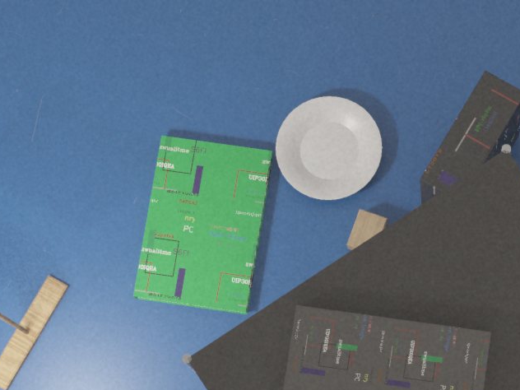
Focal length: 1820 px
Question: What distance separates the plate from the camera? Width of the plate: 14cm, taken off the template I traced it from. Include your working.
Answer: Actual size = 14.0 cm (your figure)
Endpoints: (276, 148), (381, 148)
Size in the image = 381 − 276 = 105 px
Depth = focal length × actual size / size in the image = 1820 × 14.0 / 105 = 242.7 cm
